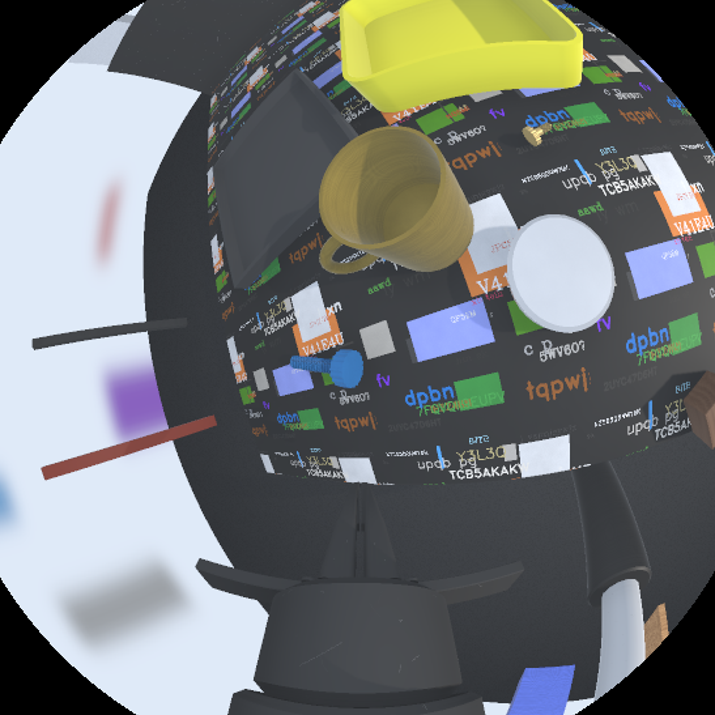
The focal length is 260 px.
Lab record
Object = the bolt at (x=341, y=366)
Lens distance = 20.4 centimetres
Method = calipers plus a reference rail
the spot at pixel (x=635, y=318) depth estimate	10 centimetres
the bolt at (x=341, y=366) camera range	20.4 centimetres
